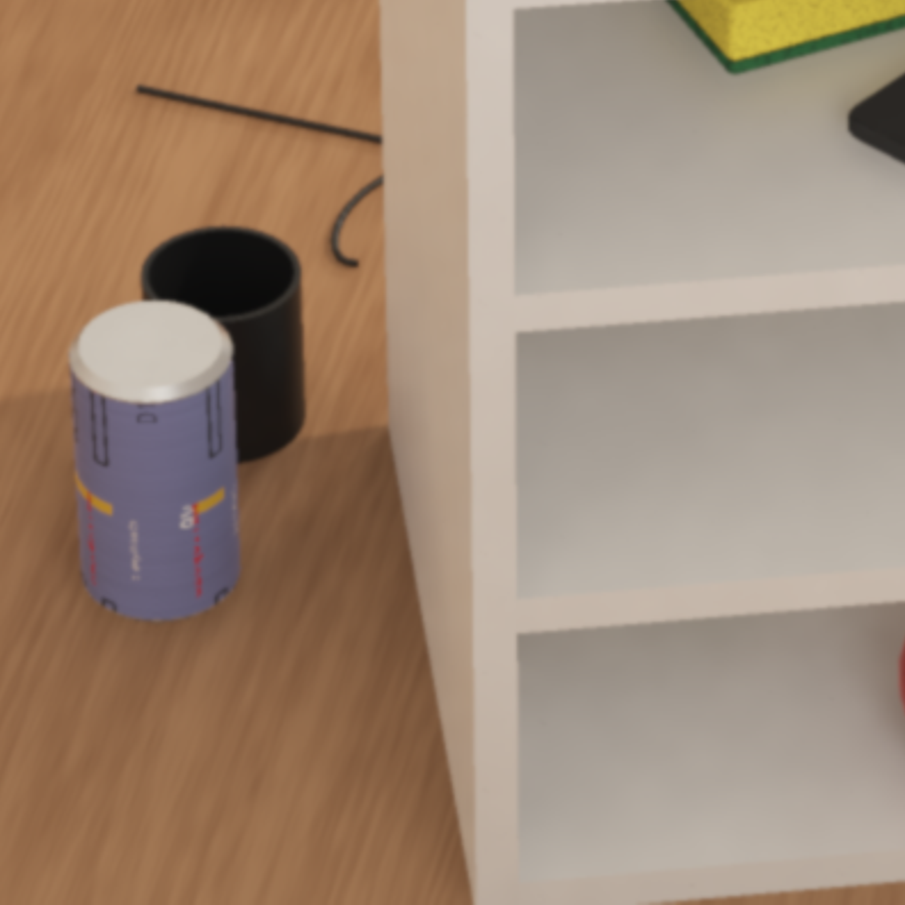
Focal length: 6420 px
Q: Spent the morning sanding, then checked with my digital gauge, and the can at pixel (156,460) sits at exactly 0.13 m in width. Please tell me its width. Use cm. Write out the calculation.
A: True span ≈ 13.0 cm, as given
Answer: 13.0 cm
